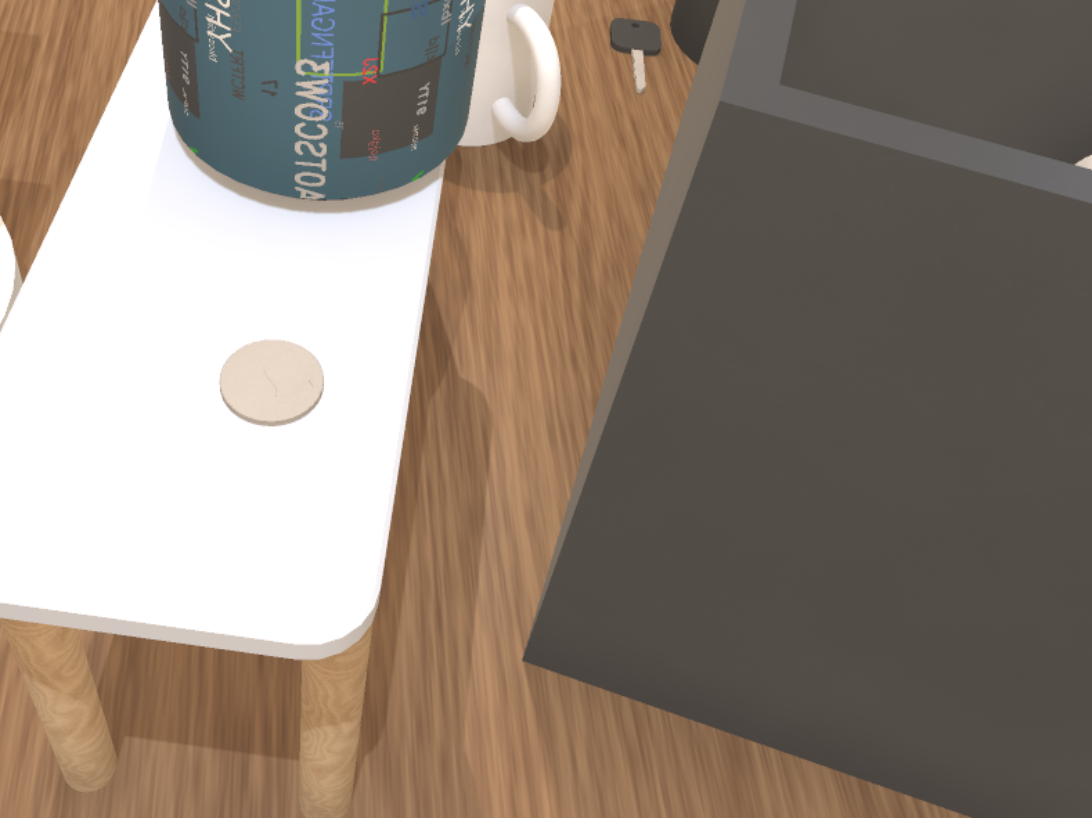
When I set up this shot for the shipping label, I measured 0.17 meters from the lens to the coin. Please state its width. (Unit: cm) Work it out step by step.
Distance = 17.0 cm, as given
Edge pixels: (220, 382), (323, 382)
Apparent size = 323 - 220 = 103 px
Focal length ≈ 1150 px
Real size = distance * apparent size / focal length = 17.0 * 103 / 1150 = 1.5 cm
